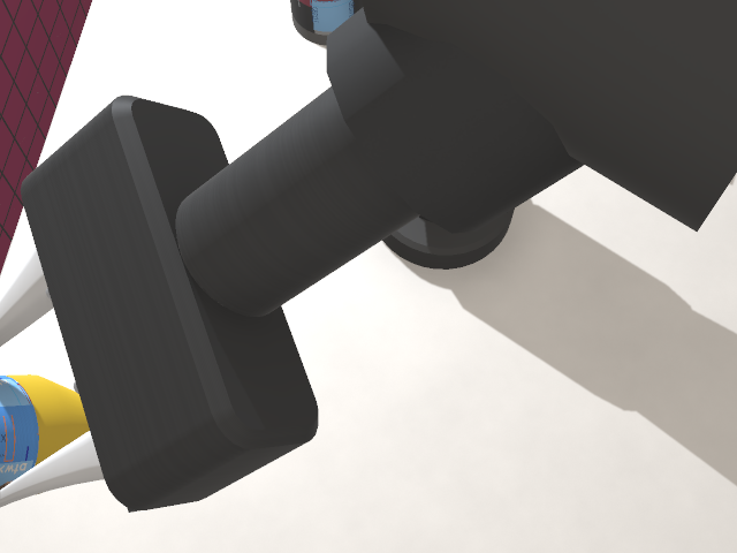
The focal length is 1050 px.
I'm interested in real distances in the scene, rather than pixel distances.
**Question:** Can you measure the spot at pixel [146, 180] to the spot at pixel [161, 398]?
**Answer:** 6.7 centimetres

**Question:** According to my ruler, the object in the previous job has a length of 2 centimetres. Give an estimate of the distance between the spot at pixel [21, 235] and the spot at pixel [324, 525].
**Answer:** 34 centimetres

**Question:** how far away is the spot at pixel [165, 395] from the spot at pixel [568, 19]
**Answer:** 16 centimetres

